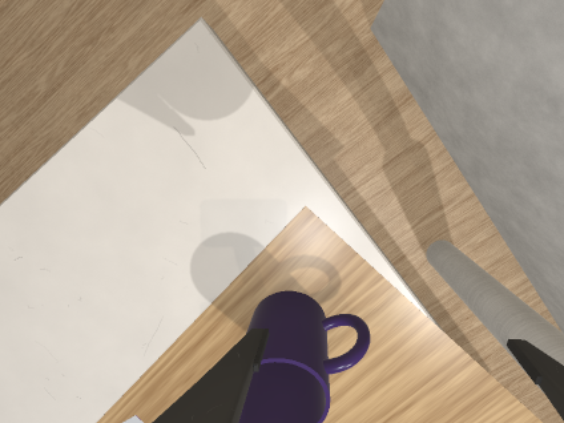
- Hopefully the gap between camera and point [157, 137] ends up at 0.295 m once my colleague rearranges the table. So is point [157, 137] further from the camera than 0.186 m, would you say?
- yes
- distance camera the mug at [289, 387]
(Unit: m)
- The distance from the camera to the mug at [289, 387] is 0.247 m.
